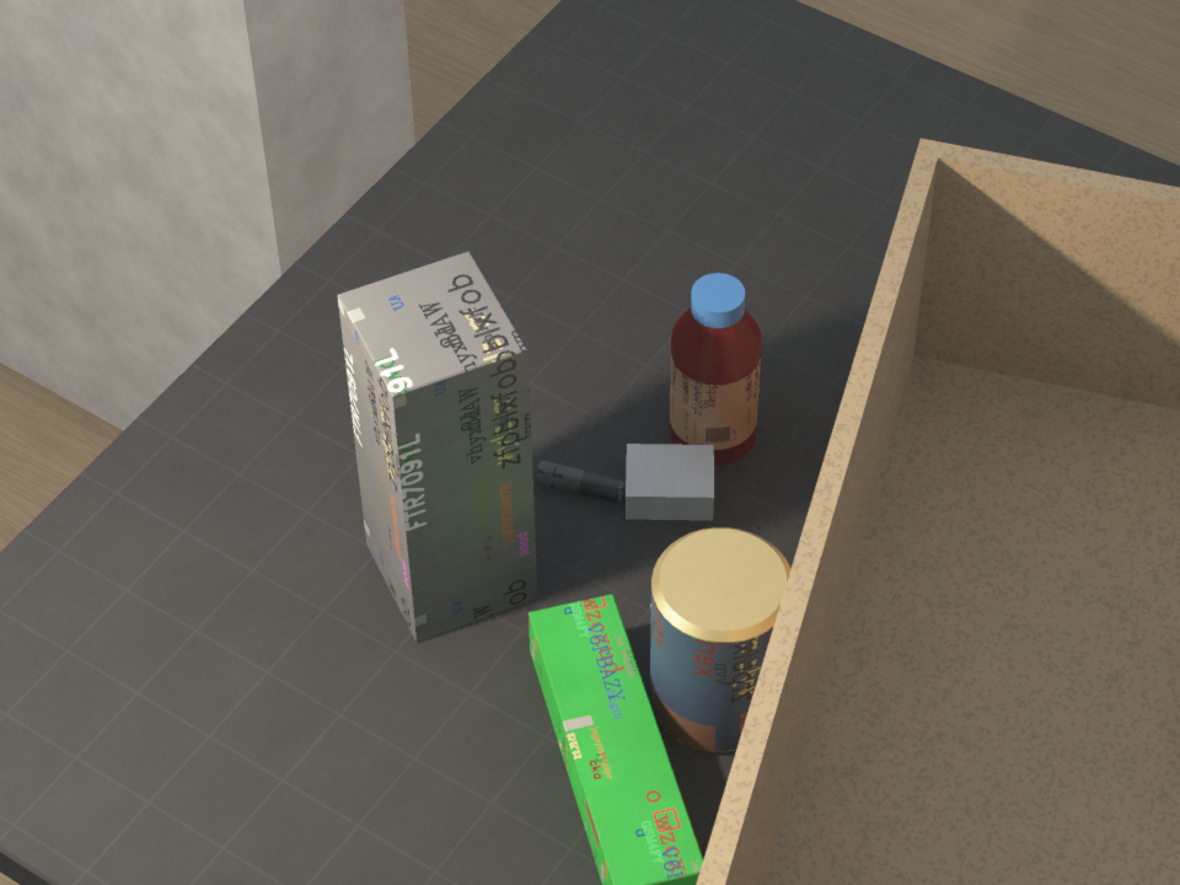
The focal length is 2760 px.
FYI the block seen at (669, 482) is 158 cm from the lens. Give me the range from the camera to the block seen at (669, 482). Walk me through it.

Distance from the camera ≈ 158.0 cm (from the question)
So the depth is 158.0 cm.
